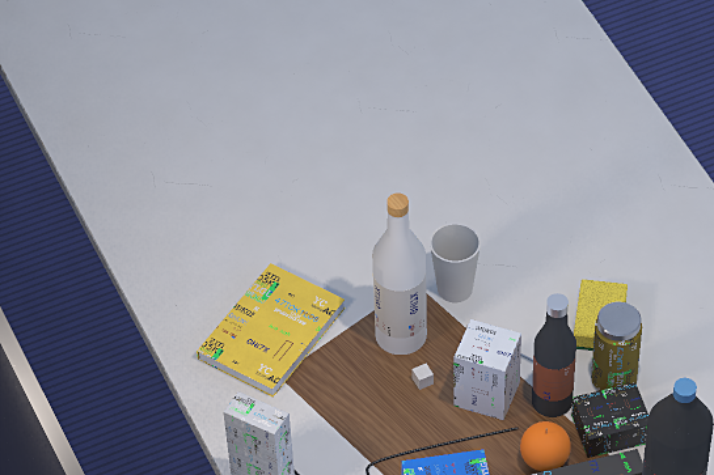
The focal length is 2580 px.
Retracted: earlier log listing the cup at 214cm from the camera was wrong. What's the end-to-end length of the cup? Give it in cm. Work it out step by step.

Distance from the camera: about 381.2 cm
Opposite edges: (455, 223), (455, 301)
Apparent size = 301 - 223 = 78 px
Actual size = distance from the camera * apparent size / focal length = 381.2 * 78 / 2580 = 11.5 cm
